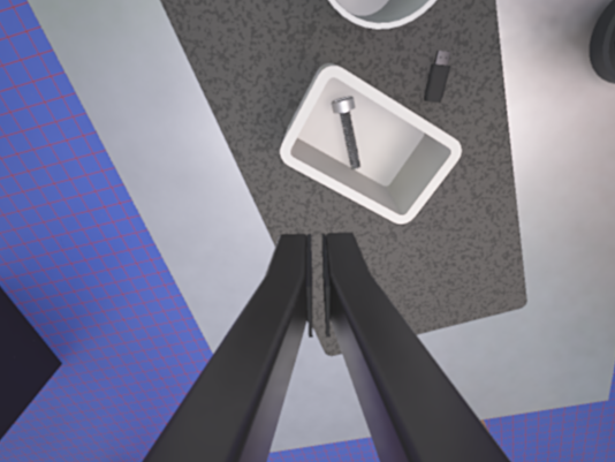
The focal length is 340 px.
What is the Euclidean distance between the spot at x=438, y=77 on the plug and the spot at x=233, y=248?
297 mm
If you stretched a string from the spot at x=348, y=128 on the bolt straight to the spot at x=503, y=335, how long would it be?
382 mm
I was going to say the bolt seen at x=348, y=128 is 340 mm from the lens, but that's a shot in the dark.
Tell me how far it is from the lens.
335 mm
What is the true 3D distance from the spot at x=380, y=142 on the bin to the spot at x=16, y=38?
1087 mm
